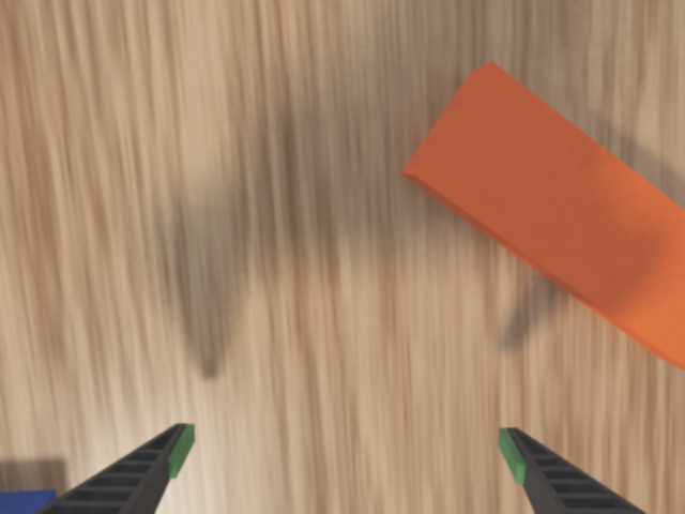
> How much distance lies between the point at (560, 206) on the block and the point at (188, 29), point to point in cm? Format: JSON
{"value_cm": 10.7}
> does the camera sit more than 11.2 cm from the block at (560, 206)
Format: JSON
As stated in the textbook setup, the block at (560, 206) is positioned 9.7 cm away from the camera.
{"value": false}
